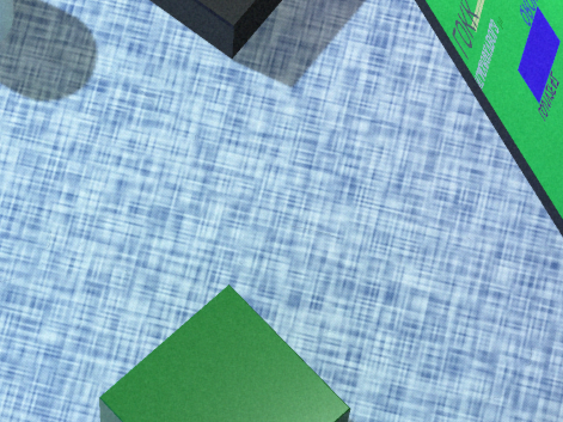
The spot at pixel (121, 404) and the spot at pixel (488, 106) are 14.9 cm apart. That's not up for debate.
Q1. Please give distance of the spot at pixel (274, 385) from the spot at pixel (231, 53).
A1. 14.7 cm

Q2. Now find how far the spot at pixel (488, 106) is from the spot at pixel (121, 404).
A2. 14.9 cm

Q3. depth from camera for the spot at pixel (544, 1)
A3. 79 cm

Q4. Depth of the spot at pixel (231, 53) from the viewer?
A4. 98.1 cm

